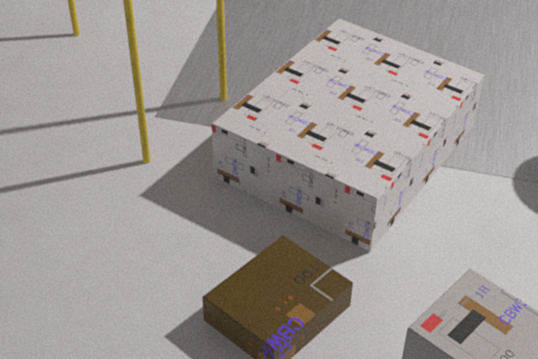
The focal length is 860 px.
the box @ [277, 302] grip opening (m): 0.093
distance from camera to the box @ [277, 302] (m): 0.641
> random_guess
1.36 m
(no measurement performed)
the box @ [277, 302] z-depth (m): 0.641
